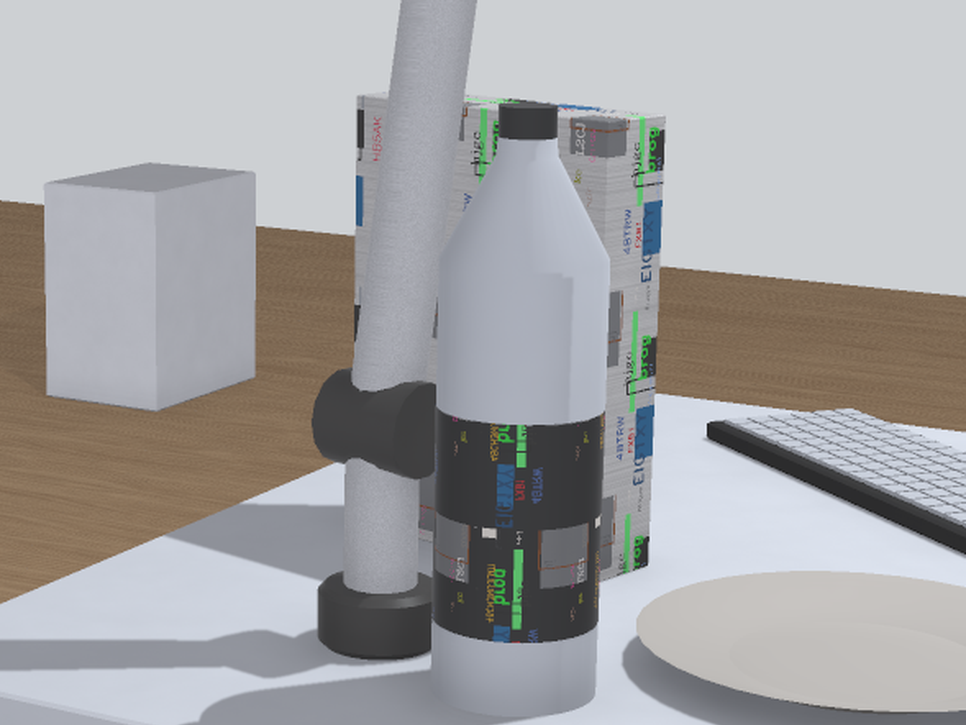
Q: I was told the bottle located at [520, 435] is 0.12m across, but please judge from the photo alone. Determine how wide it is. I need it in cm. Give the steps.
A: Distance from the camera ≈ 128.3 cm
Edges: (437, 407), (604, 411)
Span in pixels = sqrt((604 - 437)^2 + (411 - 407)^2) = 167 px
Focal length ≈ 2510 px
True span = distance from the camera * span in pixels / focal length = 128.3 * 167 / 2510 = 8.5 cm
